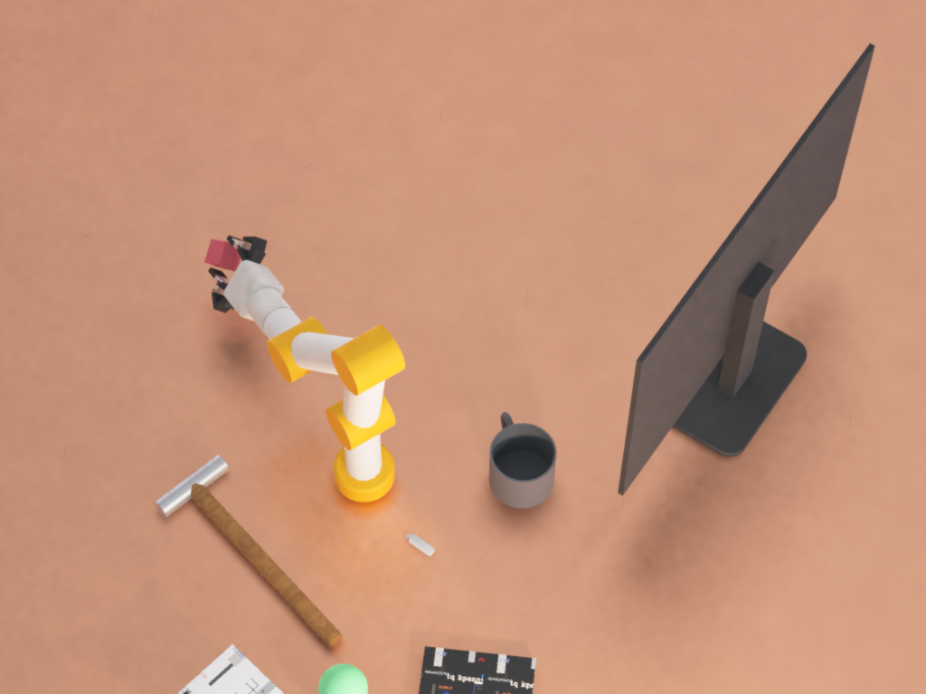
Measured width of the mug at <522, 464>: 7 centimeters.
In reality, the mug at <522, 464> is 7 centimeters wide.
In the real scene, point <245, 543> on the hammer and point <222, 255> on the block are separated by 32 centimeters, point to point.
